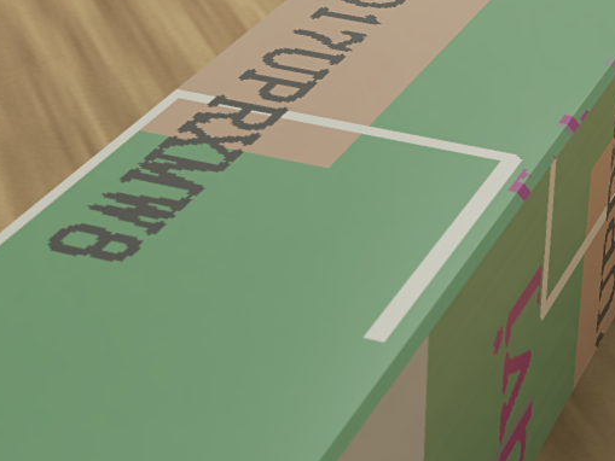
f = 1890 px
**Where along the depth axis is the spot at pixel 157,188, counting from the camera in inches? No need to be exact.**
7 in

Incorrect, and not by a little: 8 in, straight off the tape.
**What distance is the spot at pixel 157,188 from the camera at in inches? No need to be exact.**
8 in

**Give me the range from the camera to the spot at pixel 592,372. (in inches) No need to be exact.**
10 in

